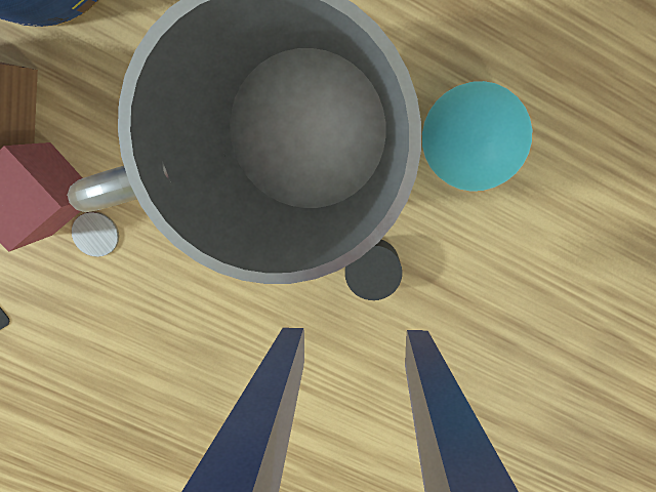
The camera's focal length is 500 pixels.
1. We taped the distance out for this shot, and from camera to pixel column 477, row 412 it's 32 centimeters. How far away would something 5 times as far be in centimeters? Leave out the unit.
160
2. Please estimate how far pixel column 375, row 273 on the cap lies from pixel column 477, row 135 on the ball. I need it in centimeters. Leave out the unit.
9.5
